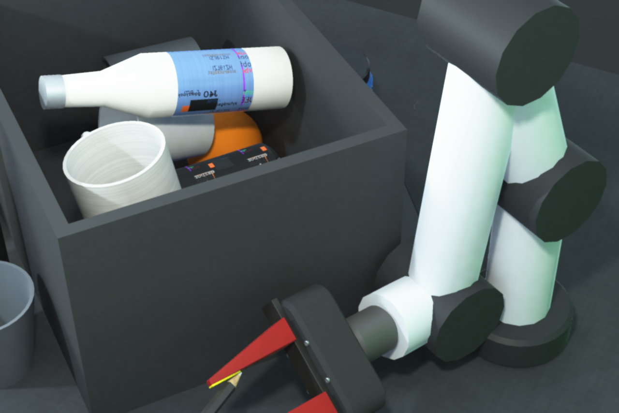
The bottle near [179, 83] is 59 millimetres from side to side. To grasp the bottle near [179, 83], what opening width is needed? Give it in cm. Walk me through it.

Physical span = 5.9 cm (from the question)
There's nothing to calculate: the width is 5.9 cm.
